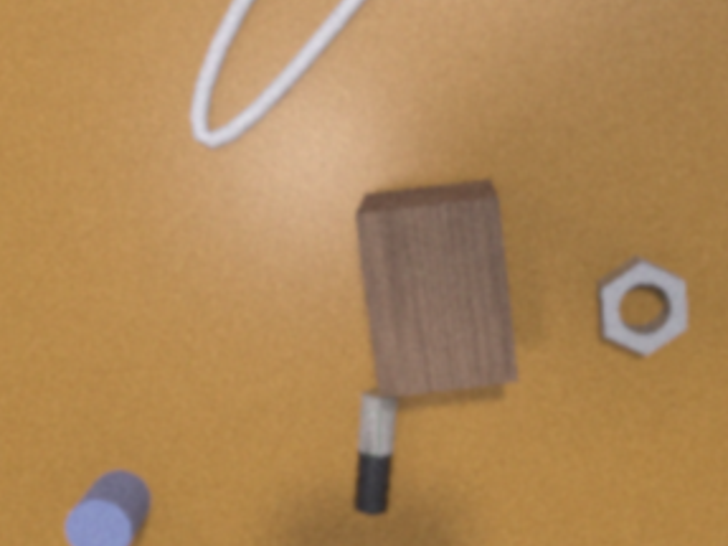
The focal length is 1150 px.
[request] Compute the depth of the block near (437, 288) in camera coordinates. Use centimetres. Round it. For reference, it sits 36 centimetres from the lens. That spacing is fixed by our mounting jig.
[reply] The answer is 36 centimetres.
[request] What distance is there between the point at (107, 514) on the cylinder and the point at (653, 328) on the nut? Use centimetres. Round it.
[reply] I get 20 centimetres.
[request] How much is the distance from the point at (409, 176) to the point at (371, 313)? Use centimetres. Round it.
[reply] It comes to 7 centimetres.
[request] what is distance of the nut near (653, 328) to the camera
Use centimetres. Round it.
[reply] 40 centimetres.
